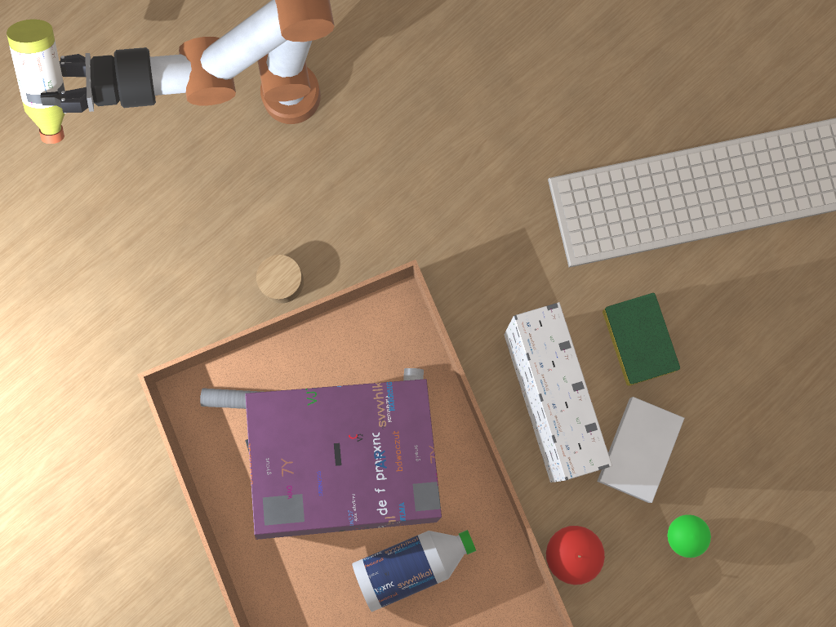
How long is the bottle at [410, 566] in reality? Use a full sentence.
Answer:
The overall length of the bottle at [410, 566] works out to 0.16 metres.
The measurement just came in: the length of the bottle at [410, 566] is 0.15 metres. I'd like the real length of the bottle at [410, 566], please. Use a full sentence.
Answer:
The true length of the bottle at [410, 566], not its pixel size, is 0.15 metres.
